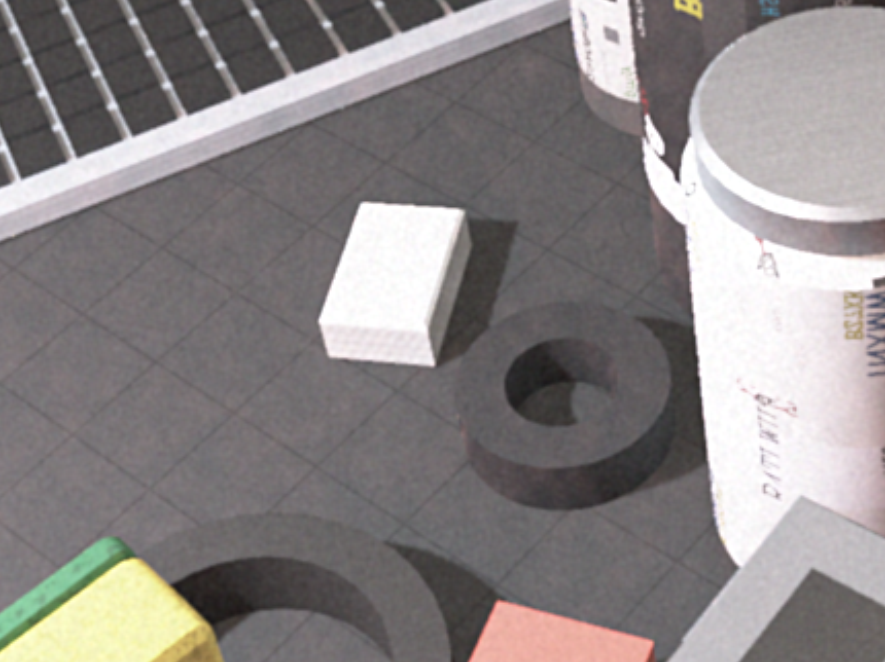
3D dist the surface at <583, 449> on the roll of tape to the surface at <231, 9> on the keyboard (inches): 9.1
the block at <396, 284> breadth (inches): 1.4
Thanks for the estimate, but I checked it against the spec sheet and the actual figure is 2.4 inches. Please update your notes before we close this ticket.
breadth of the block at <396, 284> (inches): 2.4
